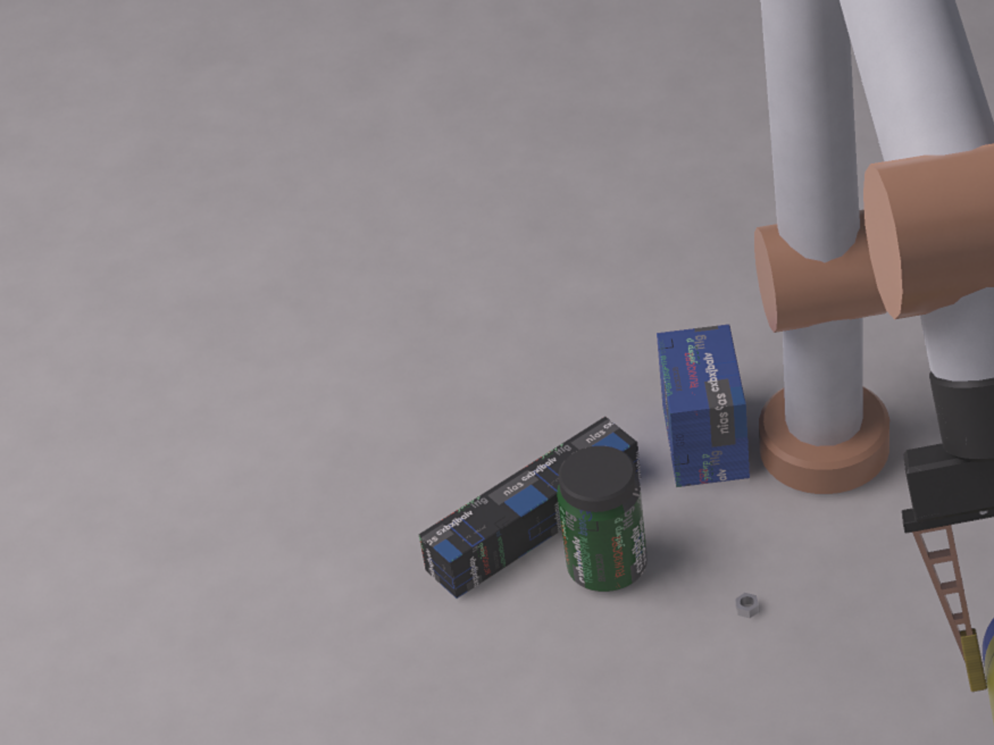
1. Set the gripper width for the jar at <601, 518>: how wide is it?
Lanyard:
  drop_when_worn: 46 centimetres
I'd estimate 6 centimetres.
